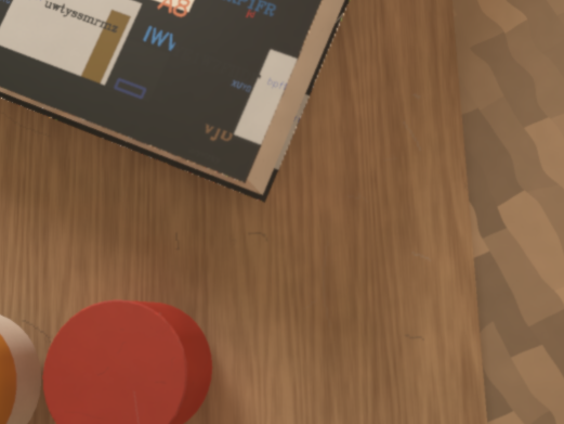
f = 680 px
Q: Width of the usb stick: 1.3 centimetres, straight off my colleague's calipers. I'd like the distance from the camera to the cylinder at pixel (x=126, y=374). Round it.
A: around 19 centimetres
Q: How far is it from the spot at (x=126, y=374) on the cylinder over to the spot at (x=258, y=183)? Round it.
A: around 7 centimetres
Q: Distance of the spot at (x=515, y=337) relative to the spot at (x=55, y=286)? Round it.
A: around 15 centimetres
